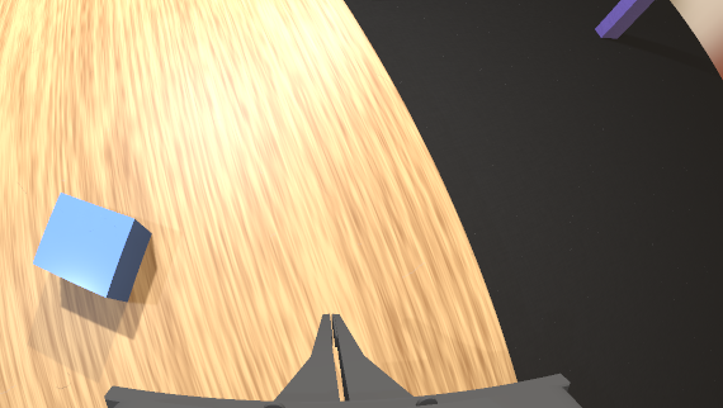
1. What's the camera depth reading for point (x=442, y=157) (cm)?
Approx. 108.9 cm.
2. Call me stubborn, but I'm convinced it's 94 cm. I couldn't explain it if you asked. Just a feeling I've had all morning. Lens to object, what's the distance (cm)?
Approx. 108.9 cm.
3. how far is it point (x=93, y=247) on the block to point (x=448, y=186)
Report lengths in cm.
Approx. 97.9 cm.
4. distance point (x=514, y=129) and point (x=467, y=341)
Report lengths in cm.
Approx. 112 cm.
